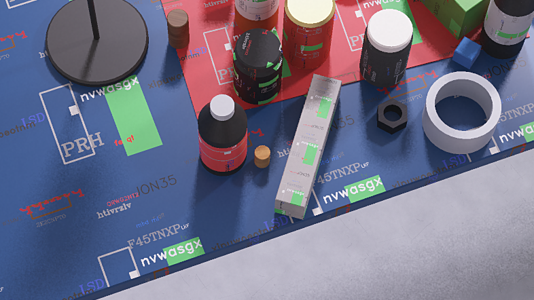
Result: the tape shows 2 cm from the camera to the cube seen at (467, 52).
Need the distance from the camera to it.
That 2 cm doesn't fit this picture. I'd estimate 1.97 m.

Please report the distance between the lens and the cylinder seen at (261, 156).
1.92 m

